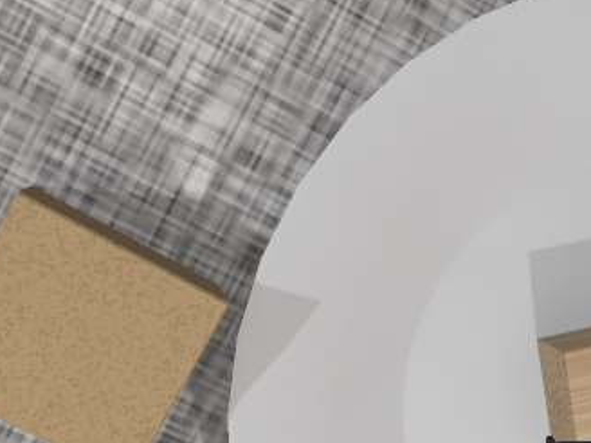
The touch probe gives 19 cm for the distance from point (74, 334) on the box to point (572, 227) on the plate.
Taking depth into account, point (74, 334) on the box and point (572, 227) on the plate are 19 cm apart.
